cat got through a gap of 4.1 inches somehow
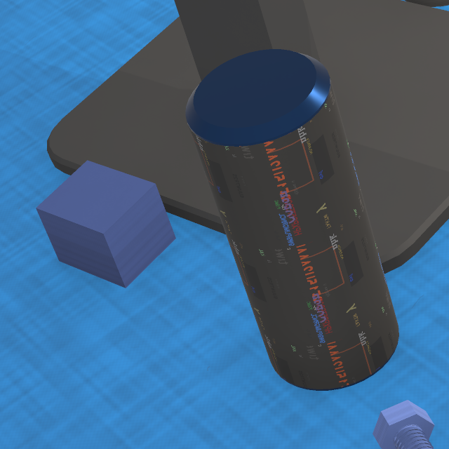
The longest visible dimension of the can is 5.5 inches.
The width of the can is 2 inches.
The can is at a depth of 23.1 inches.
